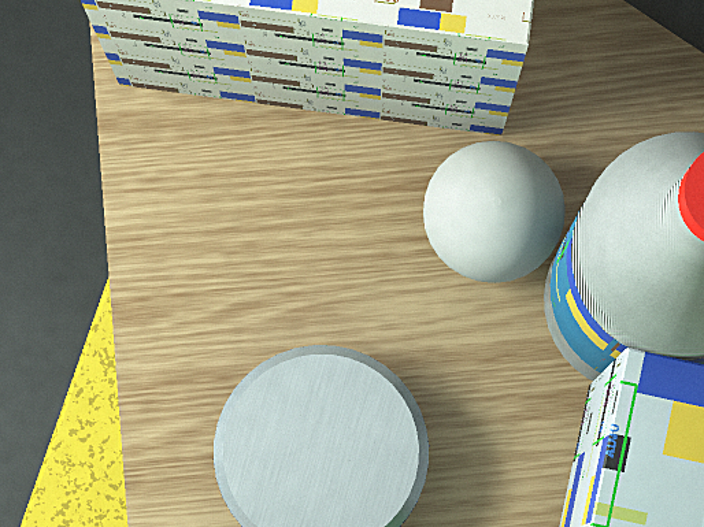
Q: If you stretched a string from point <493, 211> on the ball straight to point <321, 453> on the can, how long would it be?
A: 11.7 cm
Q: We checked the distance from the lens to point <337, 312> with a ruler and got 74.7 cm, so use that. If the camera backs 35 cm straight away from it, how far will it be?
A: 109.7 cm
